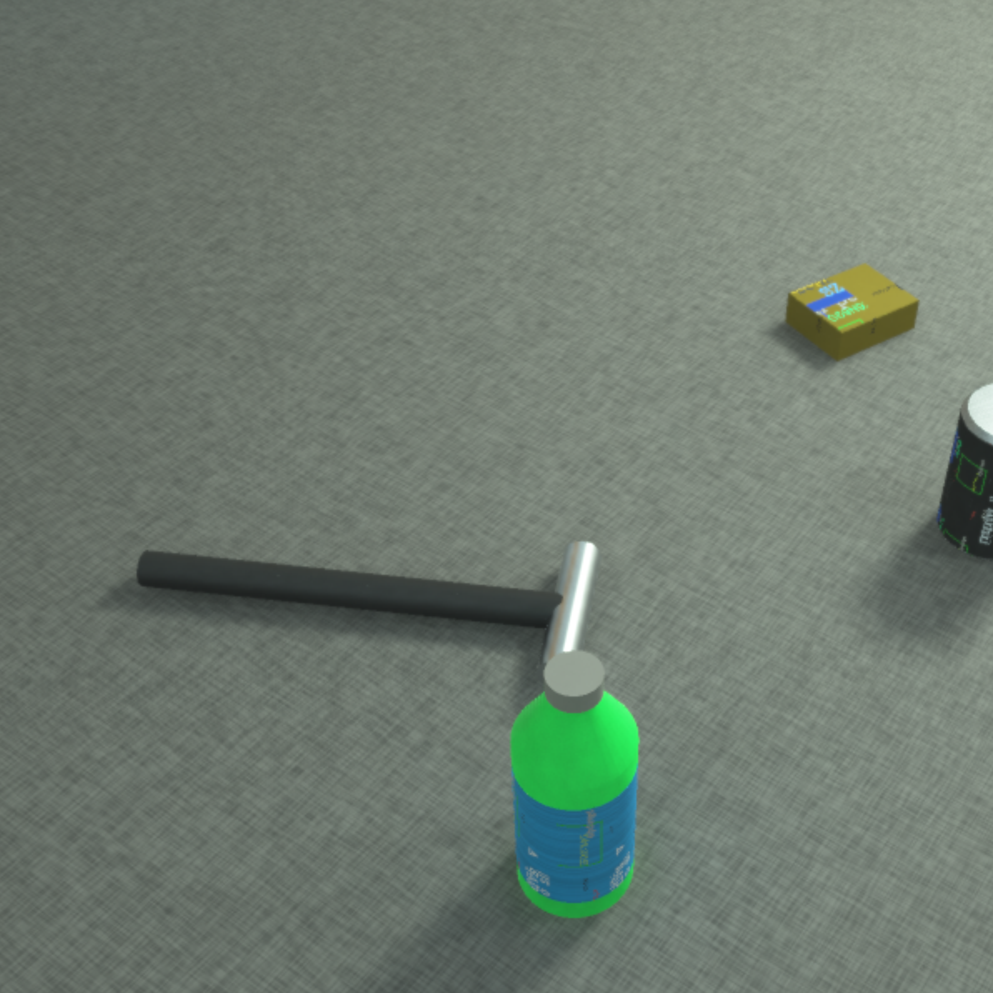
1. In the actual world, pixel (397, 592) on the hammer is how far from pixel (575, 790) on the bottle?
It comes to 27.5 centimetres.
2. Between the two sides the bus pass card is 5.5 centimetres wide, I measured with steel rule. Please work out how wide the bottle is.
Around 6.3 centimetres across.
